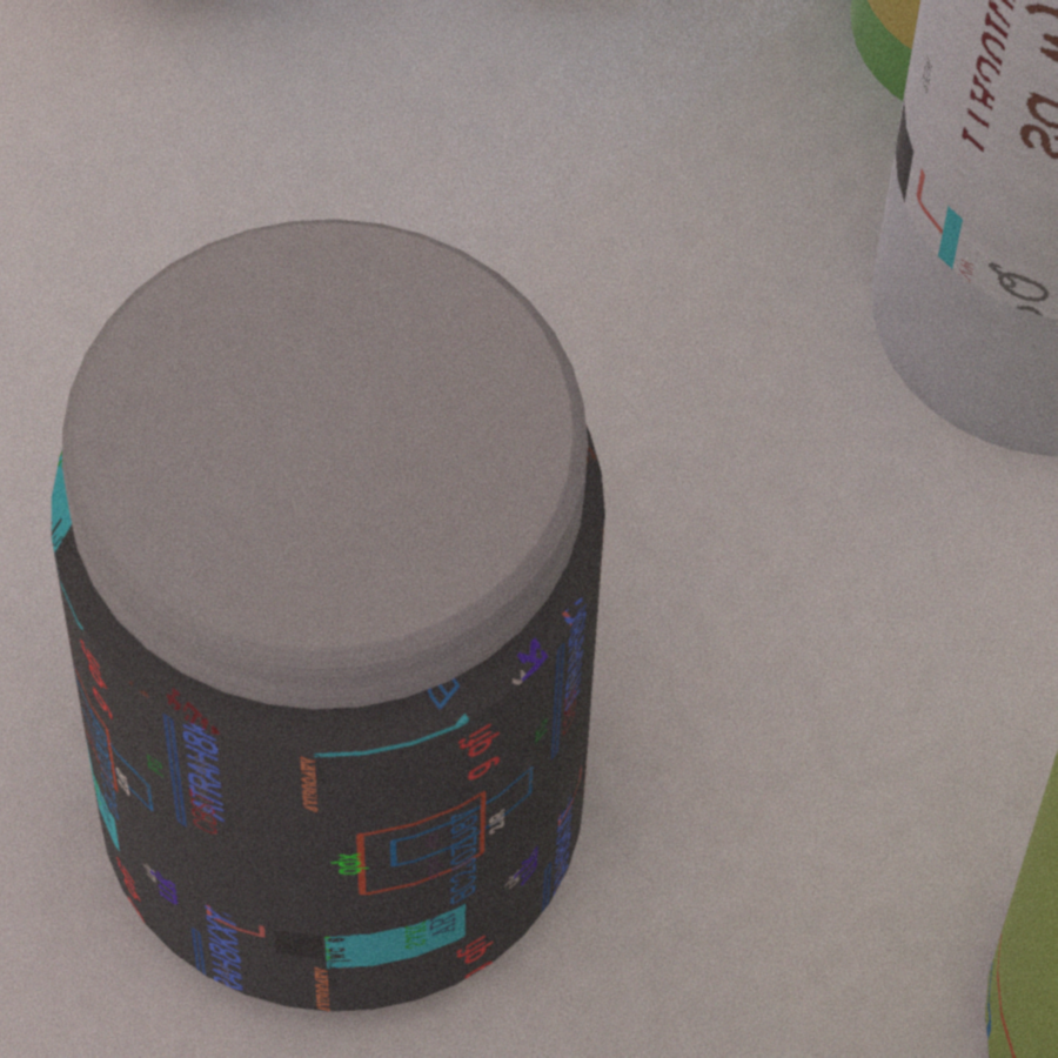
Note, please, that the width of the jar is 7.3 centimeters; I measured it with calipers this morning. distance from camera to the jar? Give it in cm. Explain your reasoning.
Physical span ≈ 7.3 cm (as stated)
Opposite edges: (62, 595), (595, 635)
Apparent span = √((595 − 62)² + (635 − 595)²) = 534 px
Focal length ≈ 3890 px
Distance from the camera = focal length × physical span / apparent span = 3890 × 7.3 / 534 = 53.2 cm
